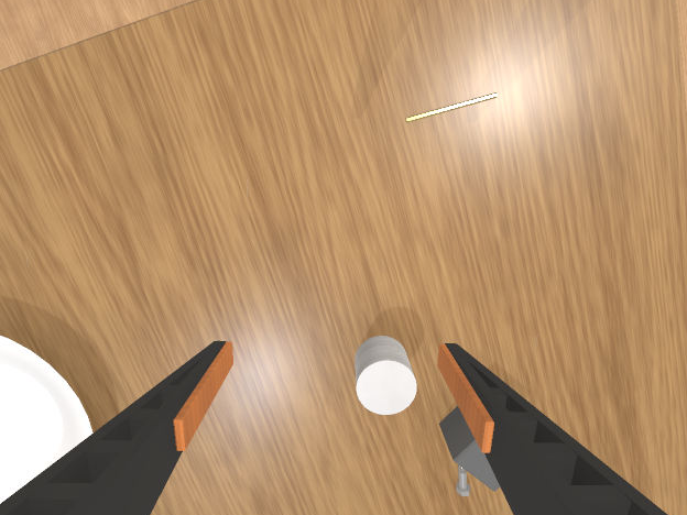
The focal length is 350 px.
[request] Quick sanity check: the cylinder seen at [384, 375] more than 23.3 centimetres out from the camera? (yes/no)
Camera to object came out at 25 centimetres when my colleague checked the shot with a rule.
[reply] yes
